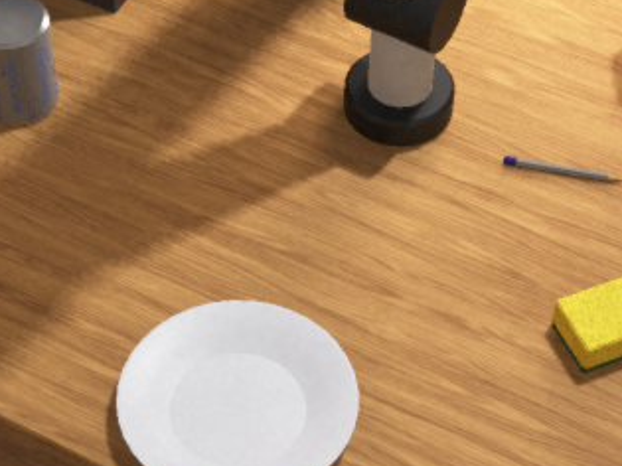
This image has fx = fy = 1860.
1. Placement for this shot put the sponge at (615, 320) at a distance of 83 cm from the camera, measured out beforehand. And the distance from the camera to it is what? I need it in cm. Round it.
83 cm.
